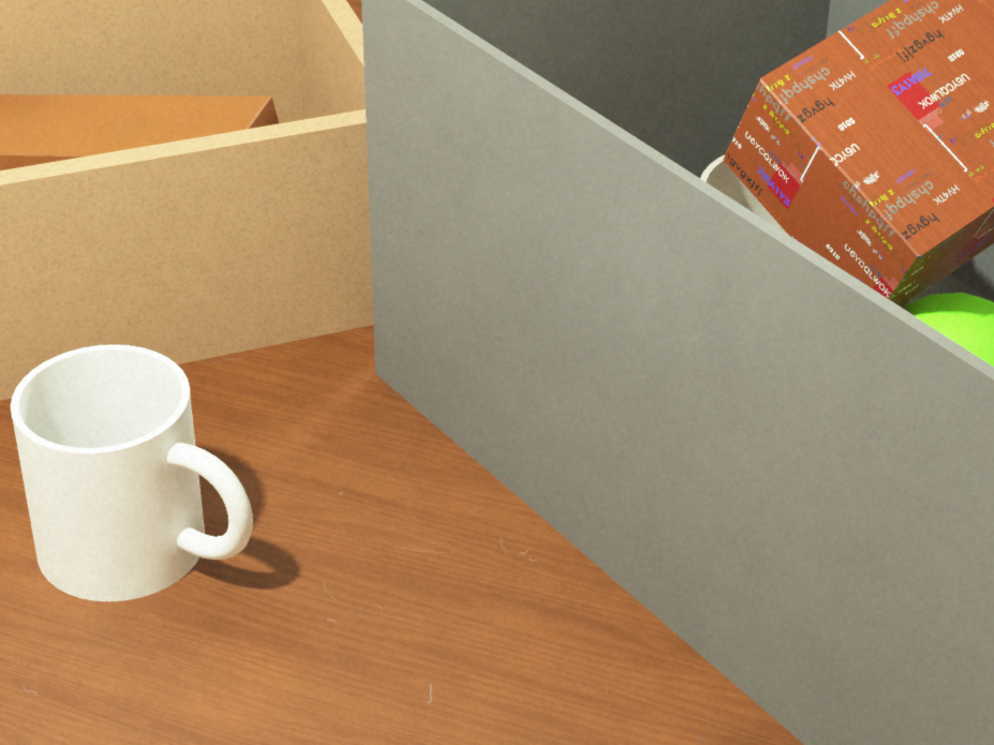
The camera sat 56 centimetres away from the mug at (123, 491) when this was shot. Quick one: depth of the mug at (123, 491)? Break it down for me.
Distance from the camera ≈ 56.0 cm (your figure)
So the depth is 56.0 cm.
